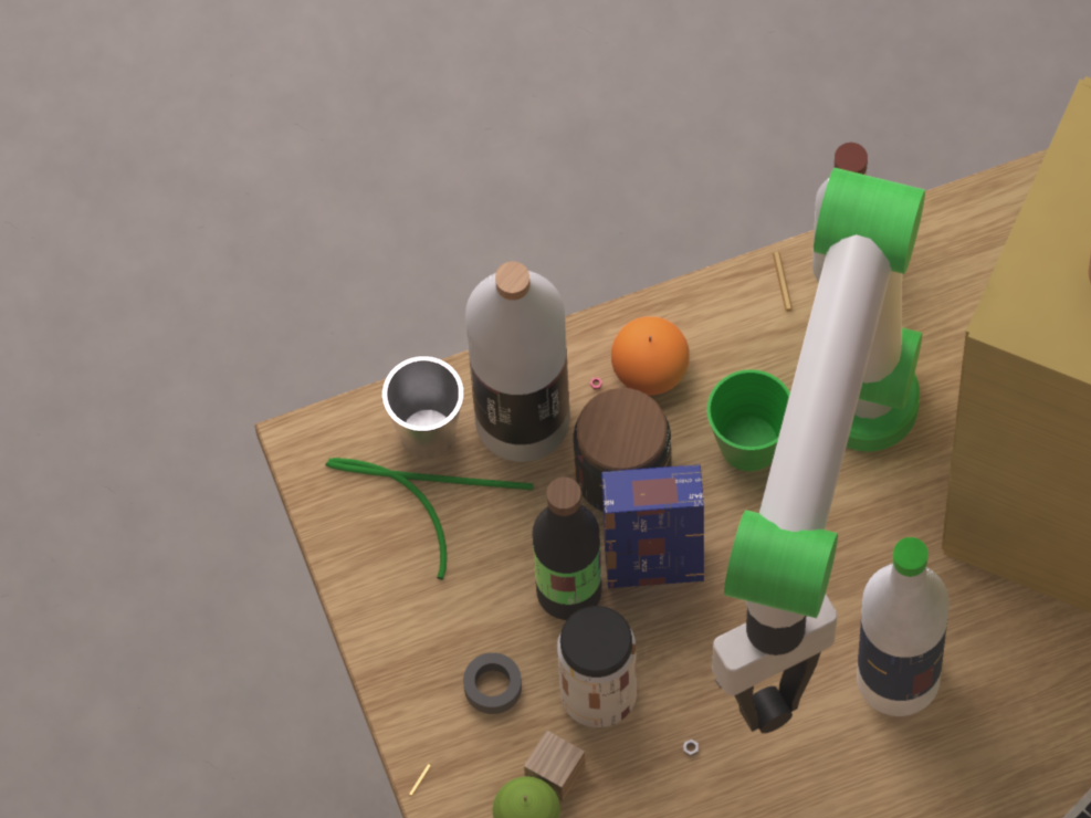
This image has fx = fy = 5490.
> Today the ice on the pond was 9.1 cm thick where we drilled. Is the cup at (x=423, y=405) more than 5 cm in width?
Yes
